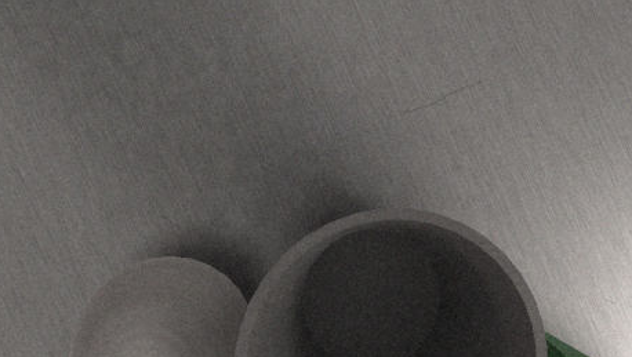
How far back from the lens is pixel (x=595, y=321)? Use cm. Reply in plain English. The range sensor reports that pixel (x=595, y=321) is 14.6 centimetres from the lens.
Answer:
It's 14.6 centimetres away.
